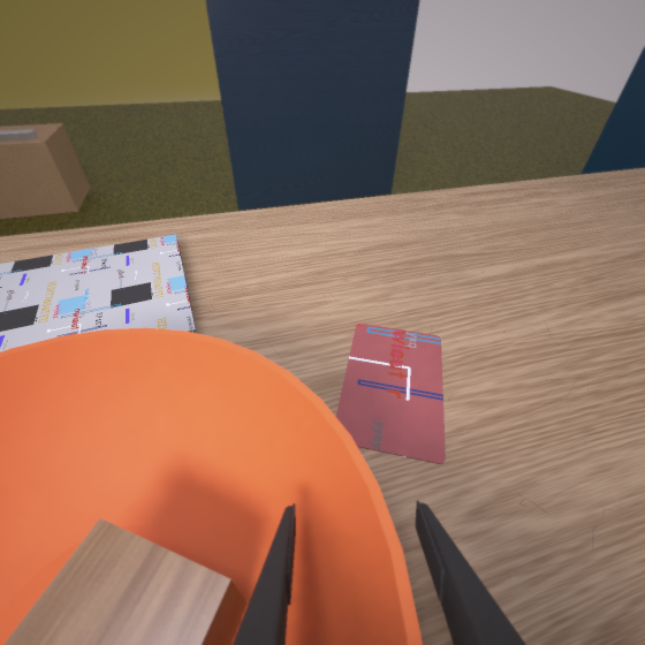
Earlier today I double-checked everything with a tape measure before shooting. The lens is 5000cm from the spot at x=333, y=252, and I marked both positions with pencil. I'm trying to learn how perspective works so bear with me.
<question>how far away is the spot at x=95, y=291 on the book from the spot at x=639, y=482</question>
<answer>32cm</answer>
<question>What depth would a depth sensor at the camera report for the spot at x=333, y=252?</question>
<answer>5000cm can't be right. It looks like about 29.6cm.</answer>
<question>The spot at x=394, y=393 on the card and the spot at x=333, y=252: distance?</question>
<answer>14.7cm</answer>
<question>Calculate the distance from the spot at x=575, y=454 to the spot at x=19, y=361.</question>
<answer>24.1cm</answer>
